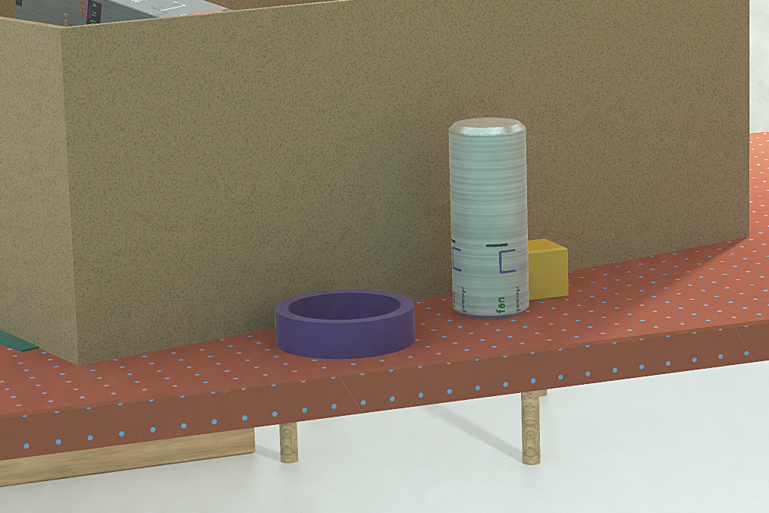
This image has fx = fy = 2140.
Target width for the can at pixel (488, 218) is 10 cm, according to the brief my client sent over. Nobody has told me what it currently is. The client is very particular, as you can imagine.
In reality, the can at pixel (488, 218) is 5 cm wide.
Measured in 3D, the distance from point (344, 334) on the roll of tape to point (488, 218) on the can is 14 cm.
